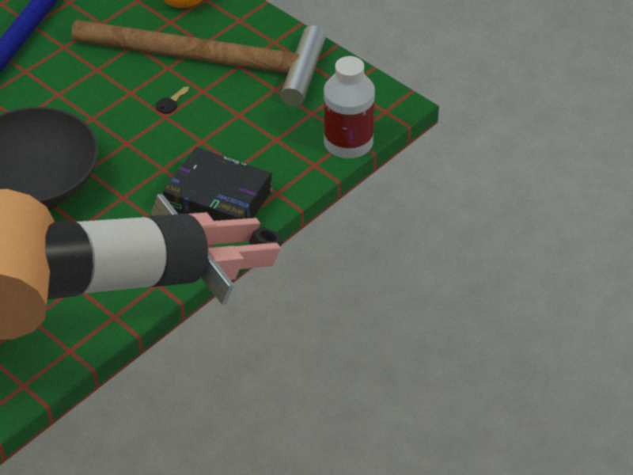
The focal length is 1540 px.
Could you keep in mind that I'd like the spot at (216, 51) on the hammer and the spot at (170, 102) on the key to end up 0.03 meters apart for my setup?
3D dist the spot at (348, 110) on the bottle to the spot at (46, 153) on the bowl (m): 0.33
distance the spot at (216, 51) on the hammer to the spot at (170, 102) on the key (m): 0.08
